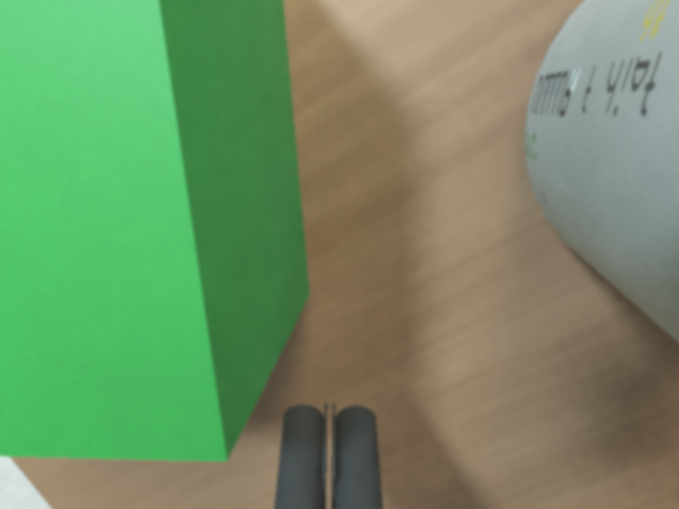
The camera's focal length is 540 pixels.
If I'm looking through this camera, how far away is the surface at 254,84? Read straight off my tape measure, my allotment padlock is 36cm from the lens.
Roughly 9.8cm from the viewpoint.
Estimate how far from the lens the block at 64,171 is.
It's roughly 6.7cm from the lens.
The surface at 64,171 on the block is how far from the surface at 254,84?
Somewhere around 4.2cm.
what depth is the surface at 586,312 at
Its depth is about 13.6cm.
